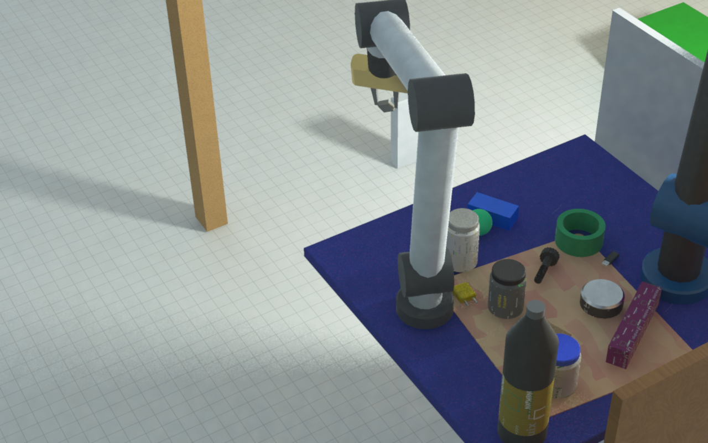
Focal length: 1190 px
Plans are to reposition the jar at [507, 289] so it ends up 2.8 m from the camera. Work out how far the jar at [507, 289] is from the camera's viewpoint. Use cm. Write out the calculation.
Real size ≈ 7.0 cm
Endpoints: (488, 287), (525, 290)
Apparent size = √((525 - 488)² + (290 - 287)²) = 37 px
Depth = focal length · real size / apparent size = 1190 · 7.0 / 37 = 225.1 cm
